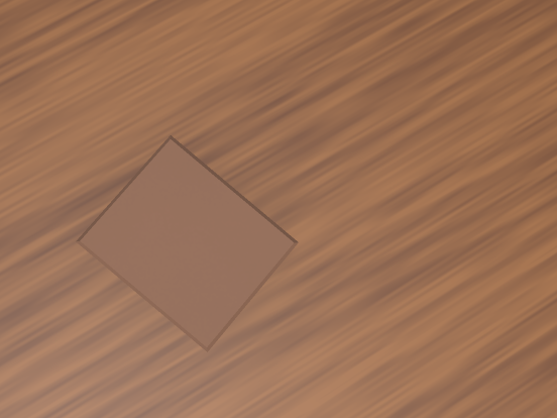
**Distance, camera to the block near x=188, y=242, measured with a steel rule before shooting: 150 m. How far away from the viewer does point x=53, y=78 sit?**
173 mm

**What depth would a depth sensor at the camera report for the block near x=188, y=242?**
That 150 m doesn't fit this picture. I'd estimate 149 mm.

